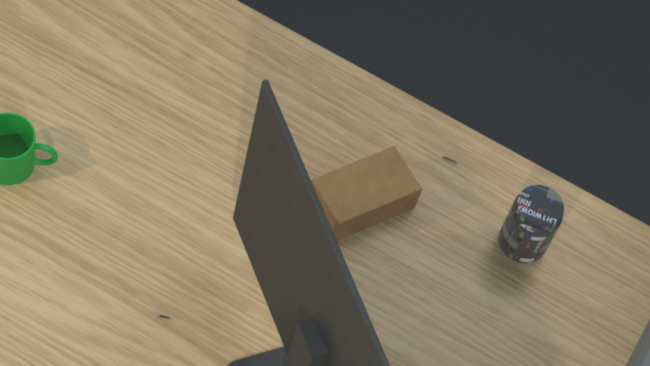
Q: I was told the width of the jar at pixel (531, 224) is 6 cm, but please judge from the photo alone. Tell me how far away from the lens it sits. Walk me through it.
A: Physical size ≈ 8.0 cm
Edge pixels: (508, 212), (554, 235)
Apparent size = √((554 − 508)² + (235 − 212)²) = 51 px
Focal length ≈ 1750 px
Distance from the camera = focal length × physical size ÷ apparent size = 1750 × 8.0 ÷ 51 = 274.5 cm
